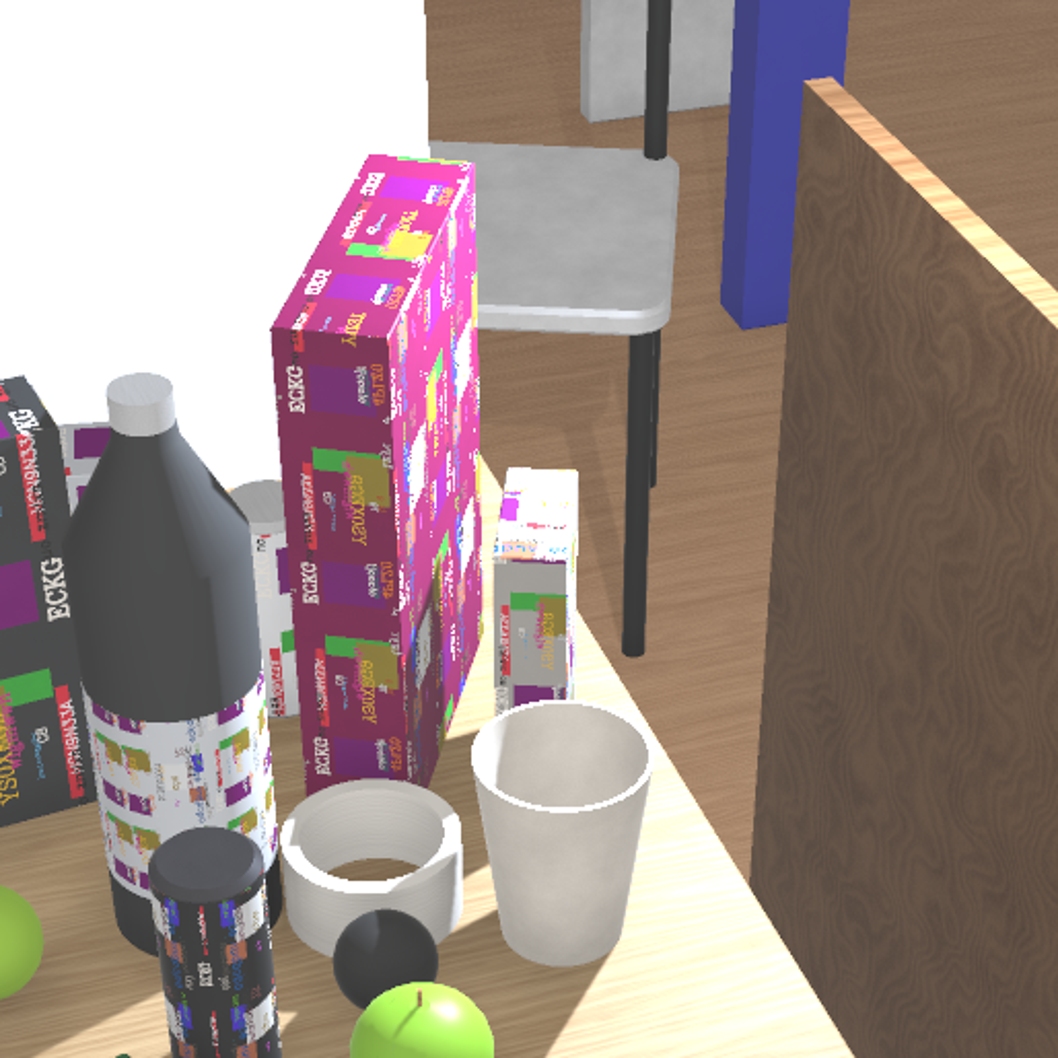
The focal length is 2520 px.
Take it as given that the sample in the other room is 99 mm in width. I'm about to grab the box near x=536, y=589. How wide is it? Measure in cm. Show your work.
Distance ≈ 130.6 cm
Edge pixels: (492, 592), (574, 593)
Apparent size = sqrt((574 - 492)^2 + (593 - 592)^2) = 82 px
Actual size = distance * apparent size / focal length = 130.6 * 82 / 2520 = 4.2 cm
